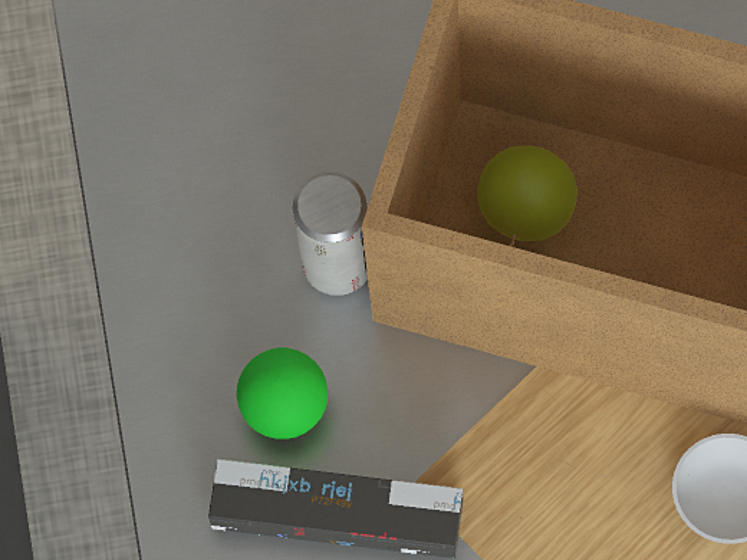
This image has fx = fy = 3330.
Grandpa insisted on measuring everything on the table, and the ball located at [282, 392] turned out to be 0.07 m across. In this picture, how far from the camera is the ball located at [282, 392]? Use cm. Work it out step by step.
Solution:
True size ≈ 7.0 cm (your figure)
Edges: (237, 393), (326, 393)
Size in the image = 326 − 237 = 89 px
Distance = focal length × true size ÷ size in the image = 3330 × 7.0 ÷ 89 = 261.9 cm
